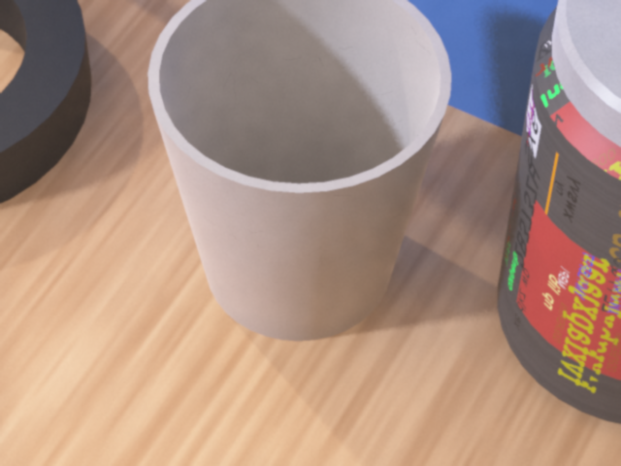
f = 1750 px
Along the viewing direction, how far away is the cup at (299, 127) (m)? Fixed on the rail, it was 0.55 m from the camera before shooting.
0.55 m

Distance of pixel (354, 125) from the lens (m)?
0.543 m

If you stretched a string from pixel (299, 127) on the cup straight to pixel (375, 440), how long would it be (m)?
0.102 m

